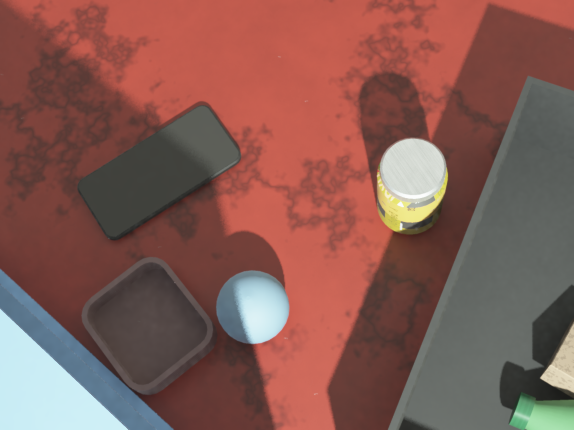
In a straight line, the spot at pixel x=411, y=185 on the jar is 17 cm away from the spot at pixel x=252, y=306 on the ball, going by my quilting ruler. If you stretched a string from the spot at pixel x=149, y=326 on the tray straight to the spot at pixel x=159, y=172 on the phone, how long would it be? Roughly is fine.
The Euclidean distance from the spot at pixel x=149, y=326 on the tray to the spot at pixel x=159, y=172 on the phone measures 15 cm.

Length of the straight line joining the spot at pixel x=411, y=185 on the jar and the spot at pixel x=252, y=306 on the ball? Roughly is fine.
Measured point to point, the spot at pixel x=411, y=185 on the jar and the spot at pixel x=252, y=306 on the ball are 17 cm apart.

